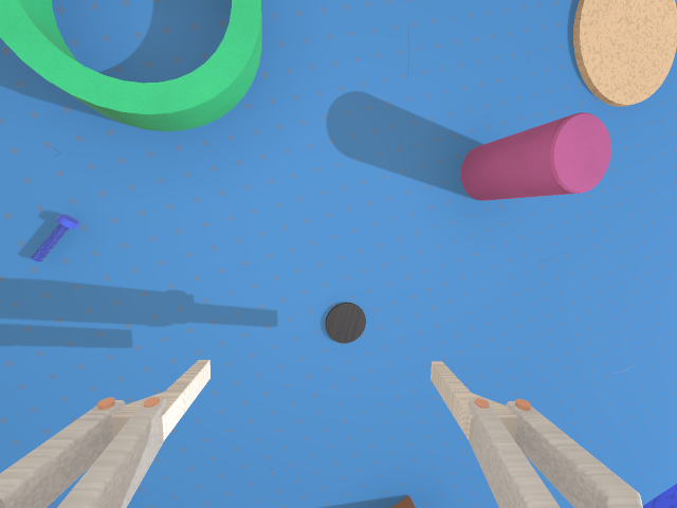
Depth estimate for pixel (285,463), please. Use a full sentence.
Pixel (285,463) has a depth from the camera of 17.6 cm.

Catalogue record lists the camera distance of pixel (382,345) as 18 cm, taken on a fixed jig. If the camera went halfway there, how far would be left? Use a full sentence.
Going by the figure you gave, it's 9 cm.

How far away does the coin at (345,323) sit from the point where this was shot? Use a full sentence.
Relative to the camera, the coin at (345,323) sits at a depth of 17 cm.

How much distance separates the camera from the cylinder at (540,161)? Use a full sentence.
The cylinder at (540,161) sits 12.7 cm from the camera.

